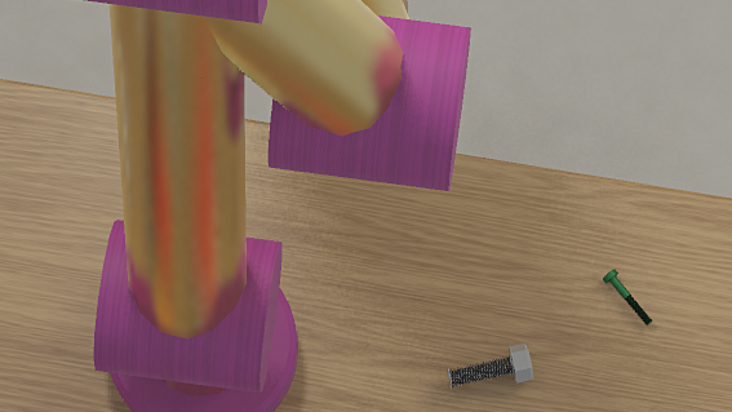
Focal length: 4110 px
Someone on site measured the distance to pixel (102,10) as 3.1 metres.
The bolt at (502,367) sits 2.3 metres from the camera.
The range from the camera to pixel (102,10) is 3.1 metres.
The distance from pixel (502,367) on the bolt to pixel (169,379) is 0.2 metres.
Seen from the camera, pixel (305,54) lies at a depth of 1.9 metres.
